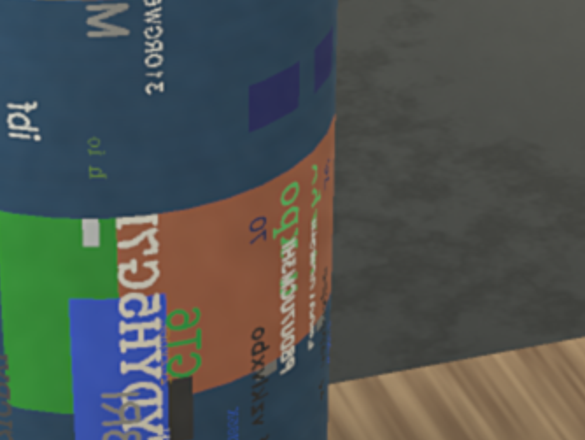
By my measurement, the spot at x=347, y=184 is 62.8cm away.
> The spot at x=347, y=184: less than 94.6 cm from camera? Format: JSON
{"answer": true}
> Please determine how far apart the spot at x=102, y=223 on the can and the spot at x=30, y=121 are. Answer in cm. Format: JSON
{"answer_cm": 2.1}
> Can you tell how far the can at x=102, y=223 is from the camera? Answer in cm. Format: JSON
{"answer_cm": 39.5}
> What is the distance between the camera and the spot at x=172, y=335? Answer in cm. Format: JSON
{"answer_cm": 40.9}
